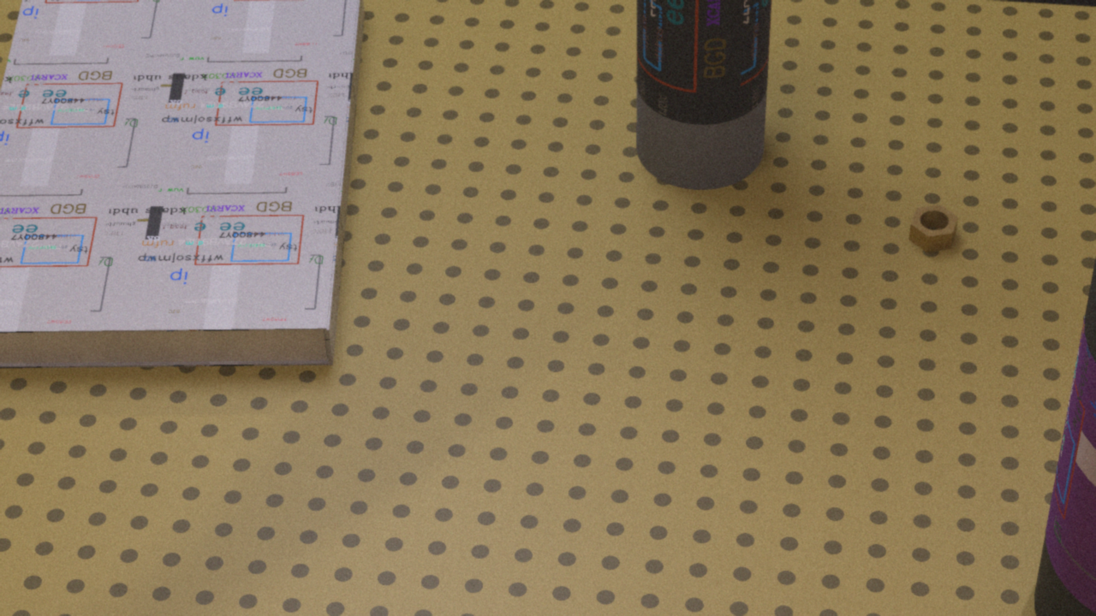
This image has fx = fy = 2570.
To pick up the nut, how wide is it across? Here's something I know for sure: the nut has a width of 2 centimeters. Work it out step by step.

Actual size = 2.0 cm (given)
No estimate is needed, so the answer is 2.0 cm.
